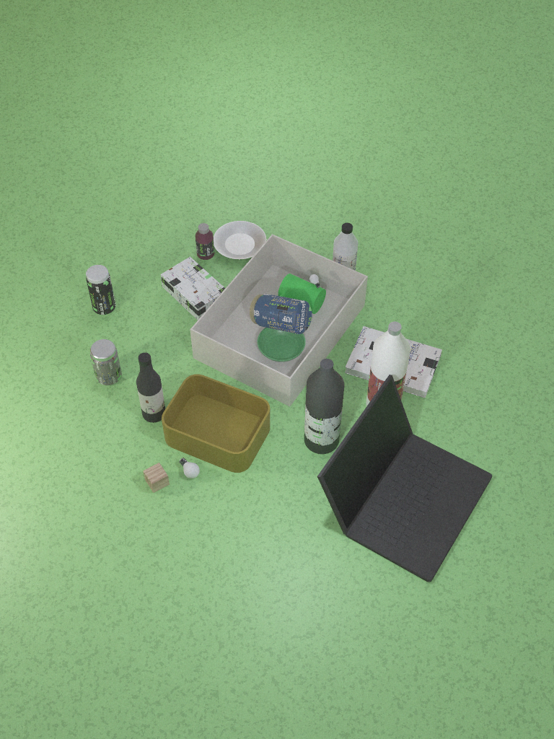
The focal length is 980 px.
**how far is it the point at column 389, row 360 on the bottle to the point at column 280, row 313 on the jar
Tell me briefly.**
Estimated: 0.36 meters.

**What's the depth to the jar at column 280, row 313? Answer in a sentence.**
I'd estimate 2.53 meters.

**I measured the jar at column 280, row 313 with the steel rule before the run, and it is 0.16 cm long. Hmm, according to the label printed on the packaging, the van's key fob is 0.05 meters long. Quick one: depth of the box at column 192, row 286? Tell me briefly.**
2.69 meters, roughly.

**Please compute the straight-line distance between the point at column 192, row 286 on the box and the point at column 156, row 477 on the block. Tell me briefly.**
~0.6 meters

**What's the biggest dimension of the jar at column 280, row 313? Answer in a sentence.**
Roughly 0.16 meters. The 0.16 cm figure must have the wrong number or unit.

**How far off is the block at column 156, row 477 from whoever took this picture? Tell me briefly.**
About 2.34 meters from the camera.

